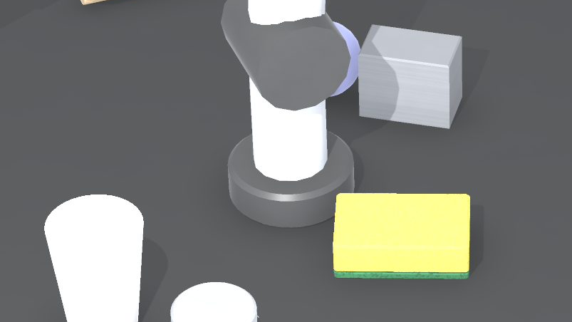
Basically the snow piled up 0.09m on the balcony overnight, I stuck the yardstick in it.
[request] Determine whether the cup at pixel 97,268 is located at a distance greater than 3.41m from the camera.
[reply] no
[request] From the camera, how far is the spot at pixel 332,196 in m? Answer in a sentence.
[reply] It's about 2.58m away.
